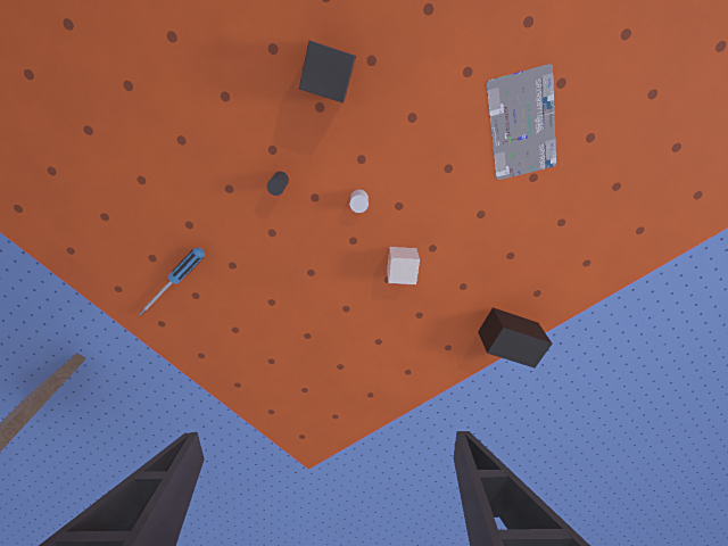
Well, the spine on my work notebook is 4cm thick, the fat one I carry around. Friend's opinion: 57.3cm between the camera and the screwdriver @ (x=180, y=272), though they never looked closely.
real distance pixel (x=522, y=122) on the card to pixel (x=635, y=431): 163.7cm.
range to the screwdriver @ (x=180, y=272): 41cm.
